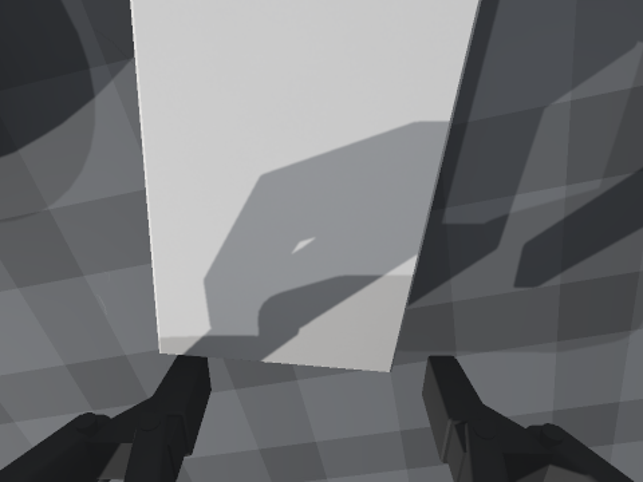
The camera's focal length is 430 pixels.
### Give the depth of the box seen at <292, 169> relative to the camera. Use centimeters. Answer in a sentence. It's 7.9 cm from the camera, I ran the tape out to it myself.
Measured from the camera, the box seen at <292, 169> is 7.9 cm away.

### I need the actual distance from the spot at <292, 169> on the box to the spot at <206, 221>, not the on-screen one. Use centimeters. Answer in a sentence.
Measured in 3D, the distance from the spot at <292, 169> on the box to the spot at <206, 221> is 2 cm.

